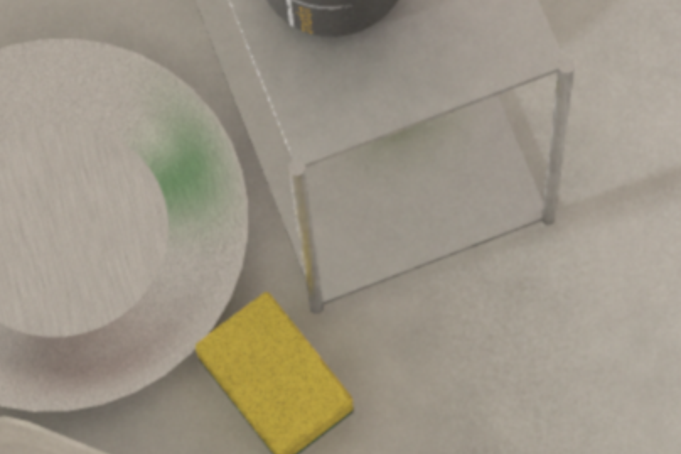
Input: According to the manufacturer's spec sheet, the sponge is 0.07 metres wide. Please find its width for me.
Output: 0.07 metres.
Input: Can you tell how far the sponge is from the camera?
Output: 2.31 metres.
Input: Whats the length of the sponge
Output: 0.11 metres.
